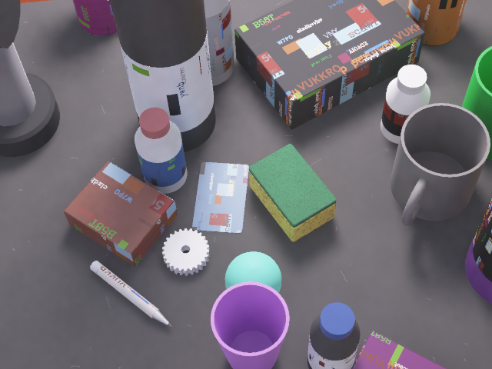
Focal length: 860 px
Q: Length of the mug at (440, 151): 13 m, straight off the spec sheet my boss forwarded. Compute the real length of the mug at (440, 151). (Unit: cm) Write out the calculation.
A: 13 m can't be right, so I'll go by the picture.
Distance ≈ 90.0 cm
Edges: (427, 220), (453, 104)
Apparent size = √((453 − 427)² + (220 − 104)²) = 119 px
Real size = distance × apparent size ÷ focal length = 90.0 × 119 ÷ 860 = 12.5 cm
